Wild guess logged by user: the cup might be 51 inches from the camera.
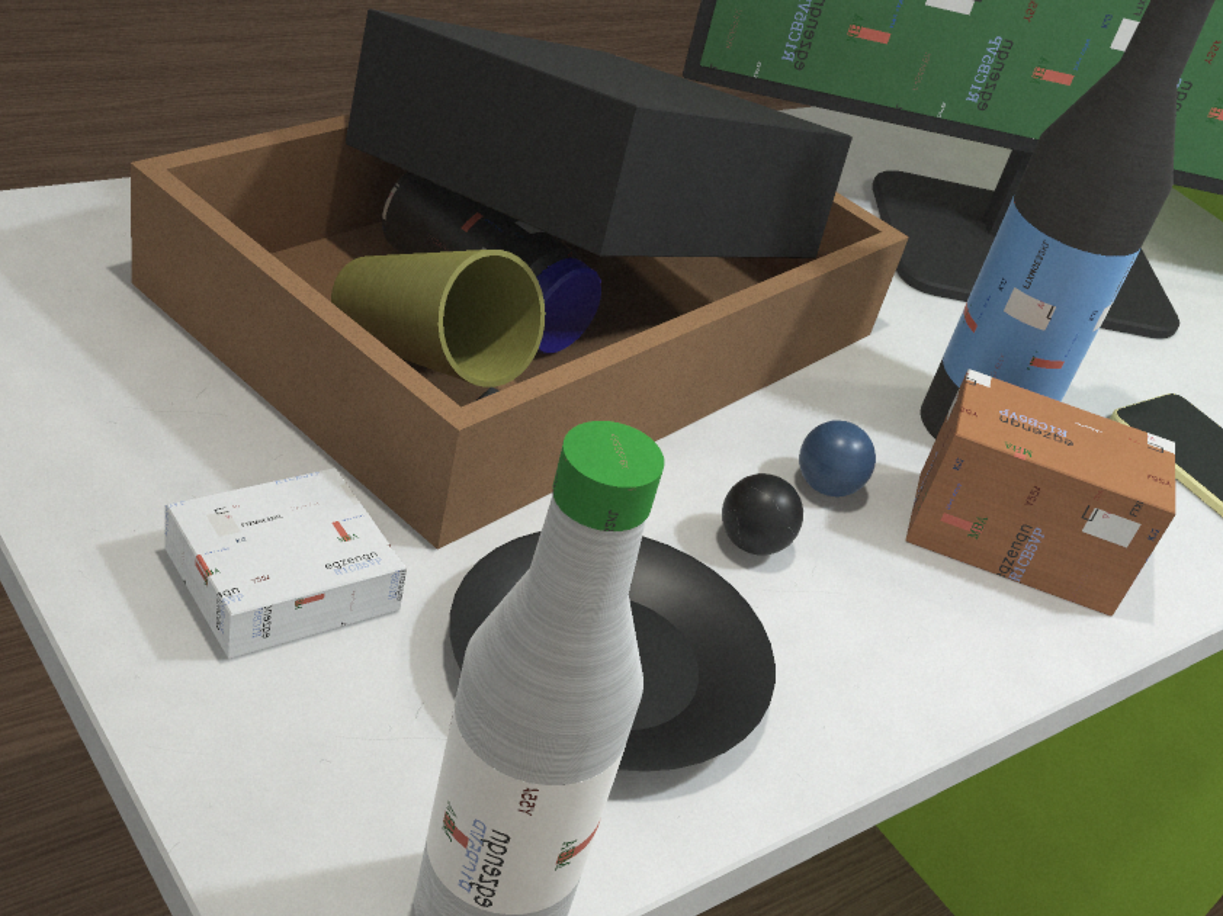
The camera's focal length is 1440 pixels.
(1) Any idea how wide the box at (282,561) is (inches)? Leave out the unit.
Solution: 3.5
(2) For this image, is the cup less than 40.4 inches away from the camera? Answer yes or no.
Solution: yes
